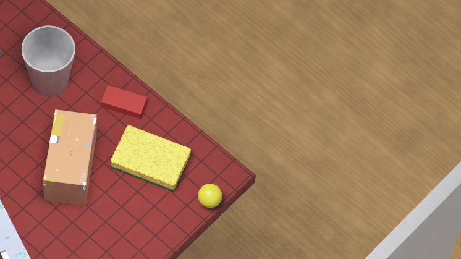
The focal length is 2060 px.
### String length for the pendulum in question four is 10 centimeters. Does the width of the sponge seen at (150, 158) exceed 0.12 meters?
no

